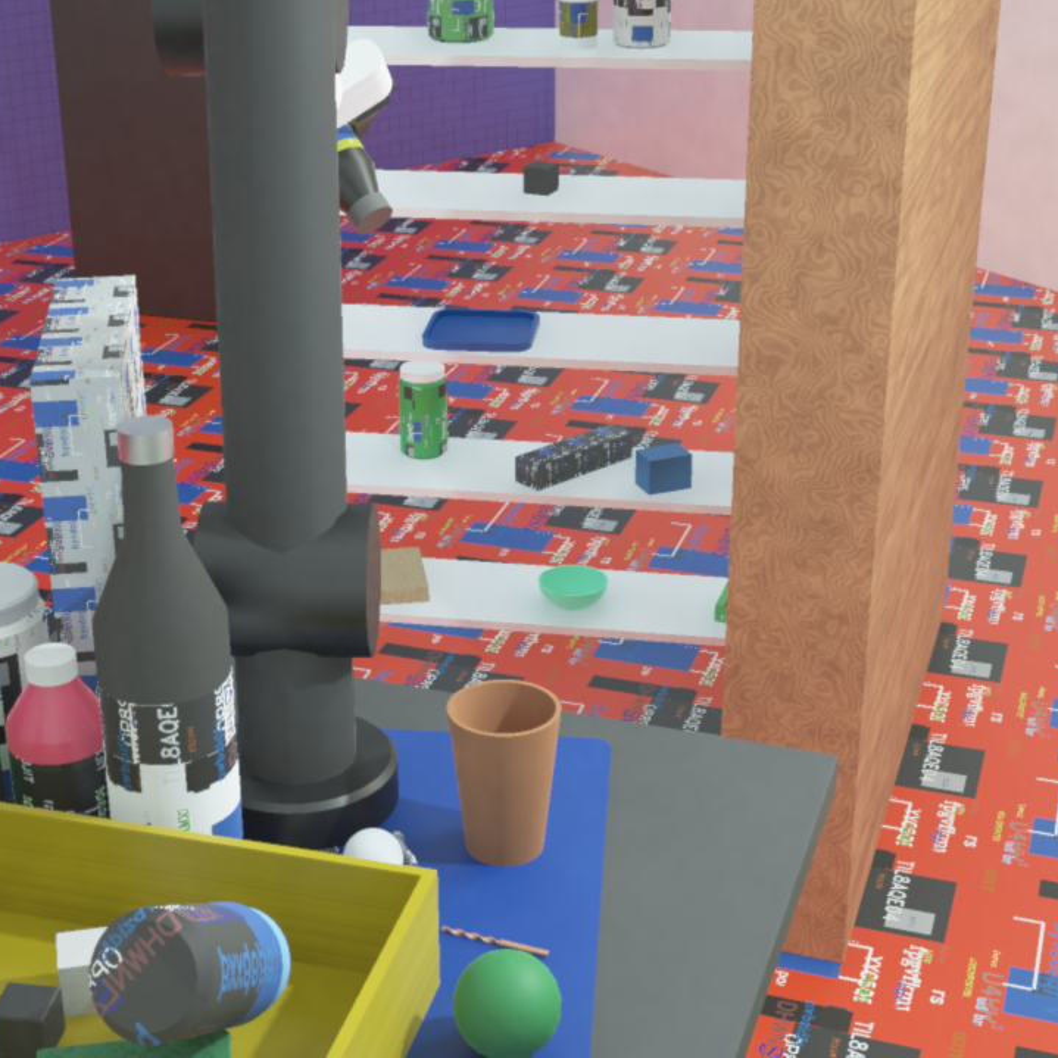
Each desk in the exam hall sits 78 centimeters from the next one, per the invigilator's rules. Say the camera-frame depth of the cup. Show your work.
Physical size ≈ 5.7 cm
Edges: (456, 773), (552, 773)
Apparent size = 552 − 456 = 96 px
Focal length ≈ 1970 px
Distance = focal length × physical size ÷ apparent size = 1970 × 5.7 ÷ 96 = 117.0 cm
